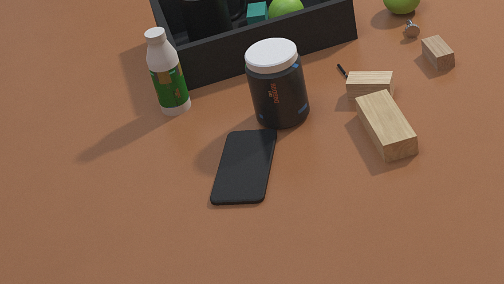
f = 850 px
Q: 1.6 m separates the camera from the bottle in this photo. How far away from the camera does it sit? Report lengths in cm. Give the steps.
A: Depth = 160.0 cm (from the question)
So the depth is 160.0 cm.
